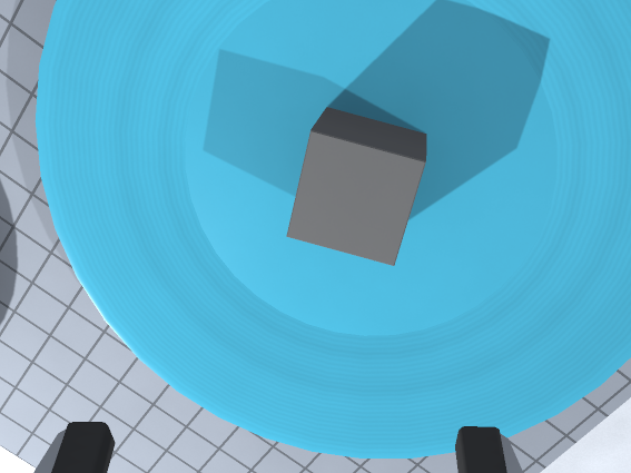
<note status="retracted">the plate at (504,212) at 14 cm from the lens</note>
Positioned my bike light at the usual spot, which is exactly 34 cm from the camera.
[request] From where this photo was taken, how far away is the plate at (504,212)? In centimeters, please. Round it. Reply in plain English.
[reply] Looks like 29 cm.
